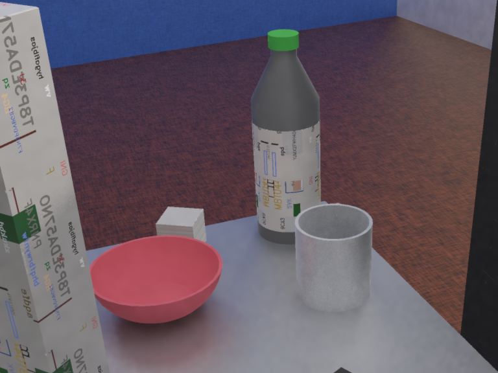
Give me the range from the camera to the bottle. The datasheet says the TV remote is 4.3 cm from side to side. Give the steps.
Actual size ≈ 6.8 cm
Edge pixels: (253, 137), (320, 135)
Size in pixels = sqrt((320 - 253)^2 + (137 - 135)^2) = 67 px
Focal length ≈ 760 px
Distance from the camera = focal length * actual size / size in pixels = 760 * 6.8 / 67 = 77.1 cm
